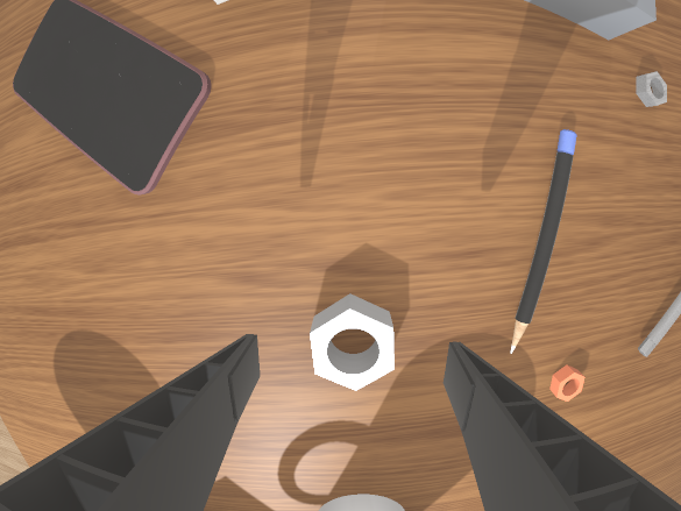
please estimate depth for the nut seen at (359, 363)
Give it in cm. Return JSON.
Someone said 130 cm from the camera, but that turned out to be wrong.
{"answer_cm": 17.5}
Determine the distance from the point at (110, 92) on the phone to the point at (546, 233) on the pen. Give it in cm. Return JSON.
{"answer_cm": 23.7}
